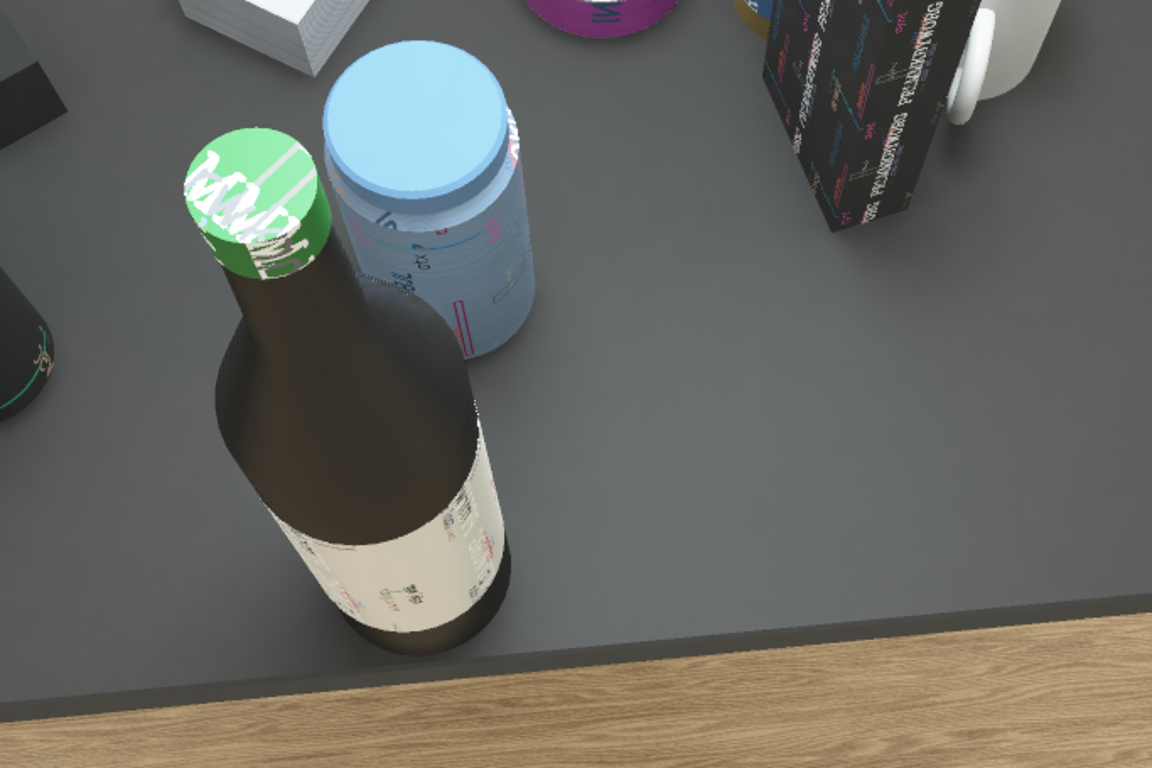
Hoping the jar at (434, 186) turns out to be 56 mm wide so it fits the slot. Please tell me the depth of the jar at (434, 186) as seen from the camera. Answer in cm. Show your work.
Real size ~ 7.0 cm
Endpoints: (348, 228), (522, 170)
Size in pixels = sqrt((522 - 348)**2 + (228 - 170)**2) = 183 px
Focal length ~ 1470 px
Distance from the camera = focal length * real size / size in pixels = 1470 * 7.0 / 183 = 56.2 cm
